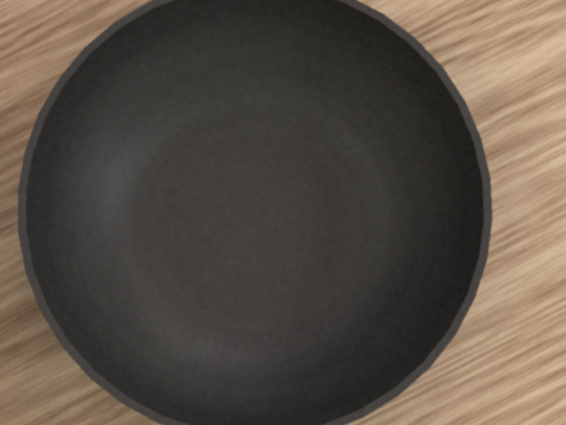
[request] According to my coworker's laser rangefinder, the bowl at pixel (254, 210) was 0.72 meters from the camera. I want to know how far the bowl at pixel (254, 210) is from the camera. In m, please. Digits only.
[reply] 0.72
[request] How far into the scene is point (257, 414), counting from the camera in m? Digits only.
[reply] 0.681
